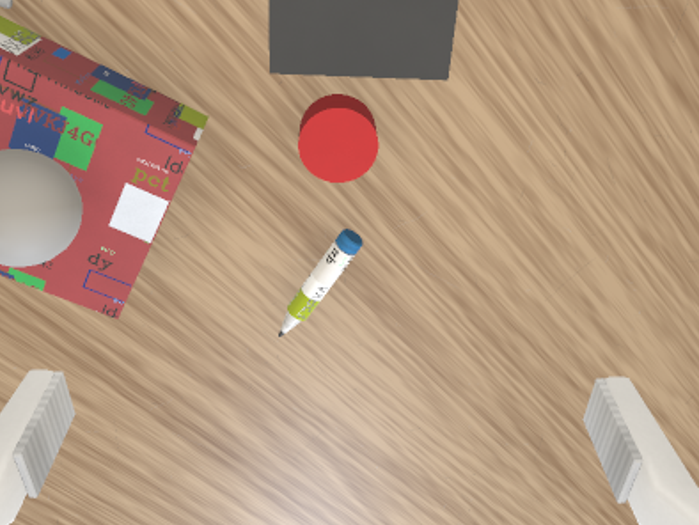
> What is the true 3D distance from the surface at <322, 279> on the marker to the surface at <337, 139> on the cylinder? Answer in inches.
Around 3.6 inches
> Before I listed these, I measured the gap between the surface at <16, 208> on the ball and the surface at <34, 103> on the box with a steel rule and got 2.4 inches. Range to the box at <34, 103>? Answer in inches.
Around 12.6 inches
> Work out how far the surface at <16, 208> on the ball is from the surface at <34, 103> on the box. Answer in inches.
2.4 inches
